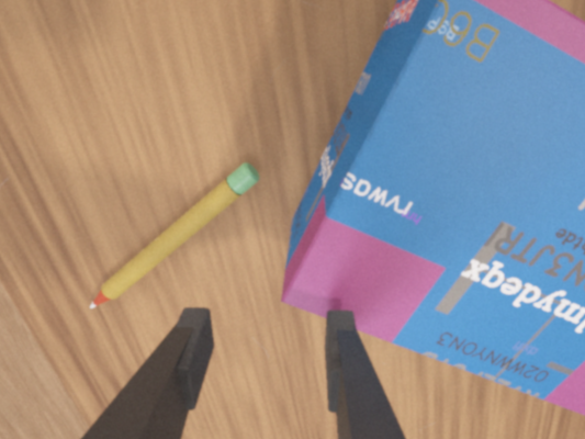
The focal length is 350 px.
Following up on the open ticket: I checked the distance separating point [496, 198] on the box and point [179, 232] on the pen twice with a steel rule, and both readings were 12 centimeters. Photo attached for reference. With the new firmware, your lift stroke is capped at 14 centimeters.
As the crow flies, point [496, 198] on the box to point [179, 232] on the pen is 12 centimeters.
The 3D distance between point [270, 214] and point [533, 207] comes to 10 centimeters.
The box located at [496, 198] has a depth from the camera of 9 centimeters.
